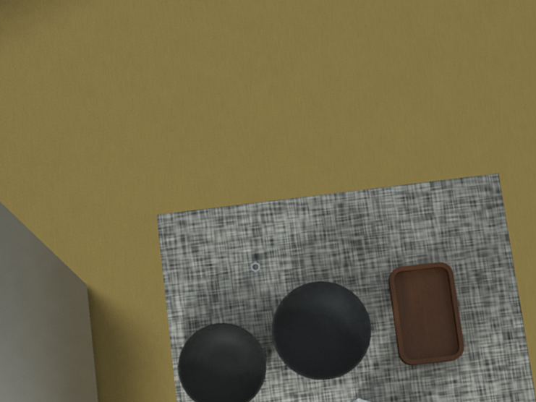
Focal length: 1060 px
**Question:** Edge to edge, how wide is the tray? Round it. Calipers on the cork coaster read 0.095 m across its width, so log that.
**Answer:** Just about 0.1 m.

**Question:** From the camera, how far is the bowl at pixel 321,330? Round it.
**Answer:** It's about 1.8 m away.

